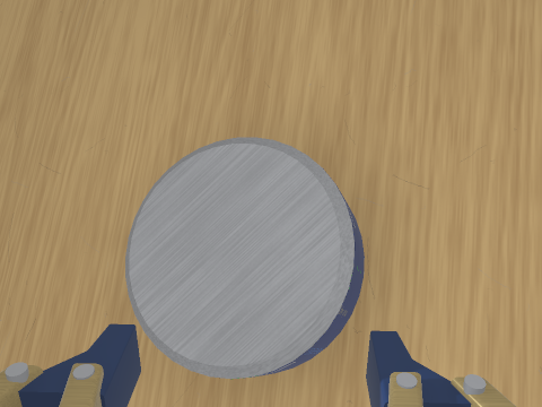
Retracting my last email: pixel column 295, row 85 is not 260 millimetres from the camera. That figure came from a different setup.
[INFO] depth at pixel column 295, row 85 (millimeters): 227
